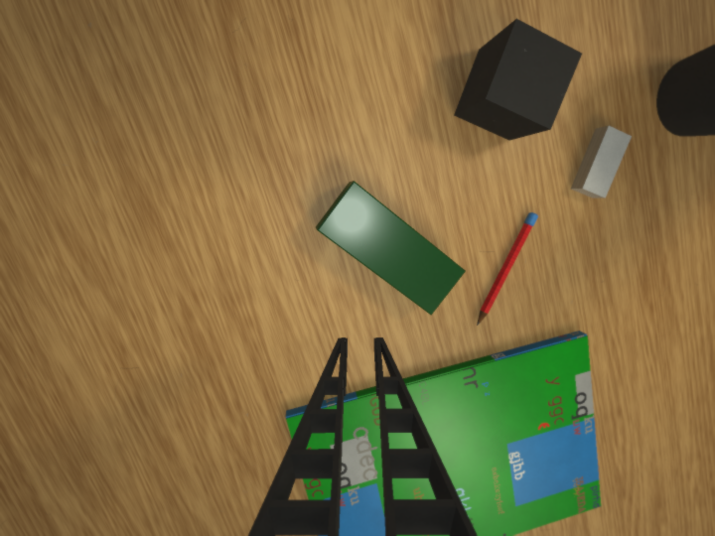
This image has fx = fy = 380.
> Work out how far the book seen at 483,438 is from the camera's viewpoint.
11.7 inches
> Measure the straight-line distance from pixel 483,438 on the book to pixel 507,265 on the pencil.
5.4 inches
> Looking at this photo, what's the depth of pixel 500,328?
11.5 inches
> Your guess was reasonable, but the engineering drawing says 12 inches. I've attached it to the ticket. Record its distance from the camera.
12 inches
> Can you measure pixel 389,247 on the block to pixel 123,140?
7.2 inches
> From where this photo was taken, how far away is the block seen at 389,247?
9.9 inches
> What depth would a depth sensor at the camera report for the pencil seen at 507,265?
11.3 inches
